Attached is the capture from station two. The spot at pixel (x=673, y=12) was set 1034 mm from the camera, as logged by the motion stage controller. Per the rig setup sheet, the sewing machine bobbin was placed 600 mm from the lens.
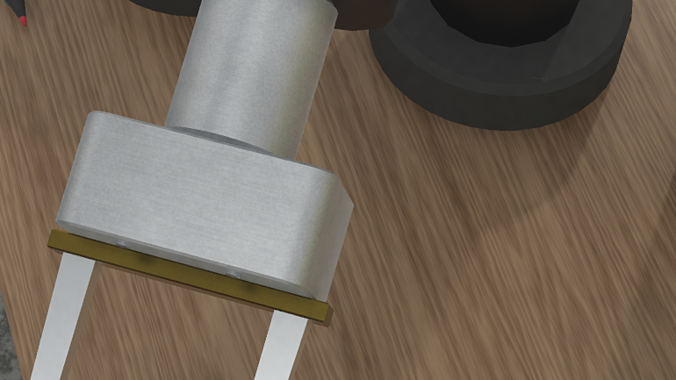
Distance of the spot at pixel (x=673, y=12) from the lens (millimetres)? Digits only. 1034
